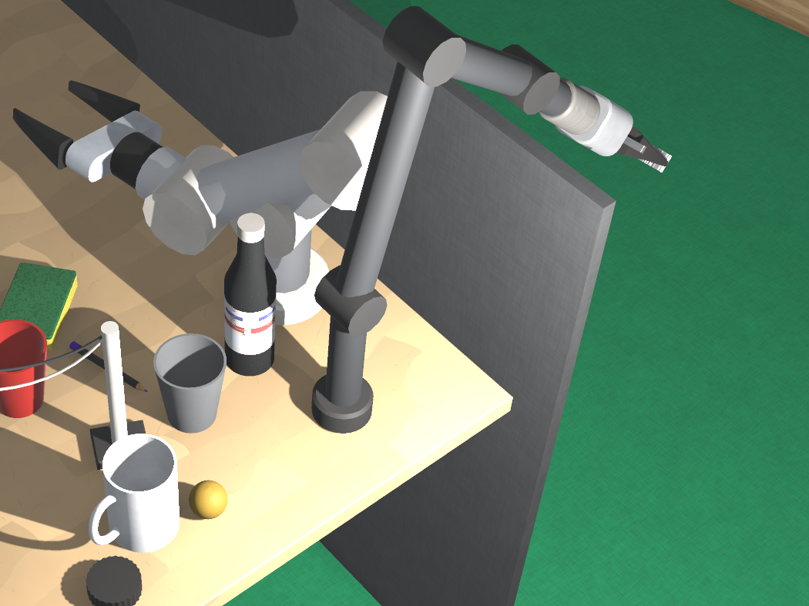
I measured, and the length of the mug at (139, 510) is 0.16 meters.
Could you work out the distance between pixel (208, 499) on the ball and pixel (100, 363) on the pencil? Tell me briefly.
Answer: Straight line: 0.32 meters.
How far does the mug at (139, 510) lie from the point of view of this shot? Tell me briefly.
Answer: Depth: 2.04 meters.
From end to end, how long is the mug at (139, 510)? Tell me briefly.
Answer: 0.16 meters, going by the figure you gave.
